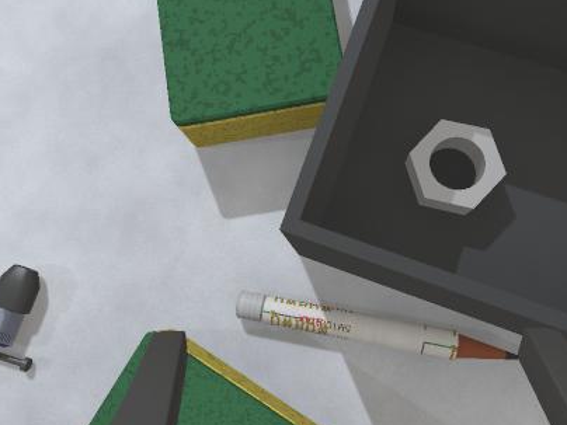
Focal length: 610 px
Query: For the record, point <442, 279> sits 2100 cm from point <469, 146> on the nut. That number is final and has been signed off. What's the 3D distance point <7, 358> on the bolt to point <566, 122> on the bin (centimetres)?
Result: ~25.2 cm
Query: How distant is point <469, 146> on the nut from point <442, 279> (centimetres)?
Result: Roughly 9.5 cm. The 2100 cm figure must have the wrong number or unit.
